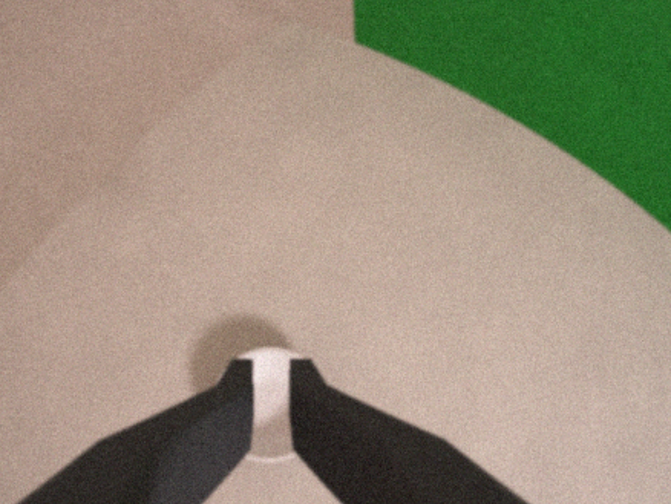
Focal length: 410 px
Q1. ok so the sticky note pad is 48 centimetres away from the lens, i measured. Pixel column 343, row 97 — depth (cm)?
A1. 39.2 cm

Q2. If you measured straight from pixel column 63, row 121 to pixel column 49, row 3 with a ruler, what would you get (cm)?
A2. 136.4 cm

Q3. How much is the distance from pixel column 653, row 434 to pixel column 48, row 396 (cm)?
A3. 51.2 cm

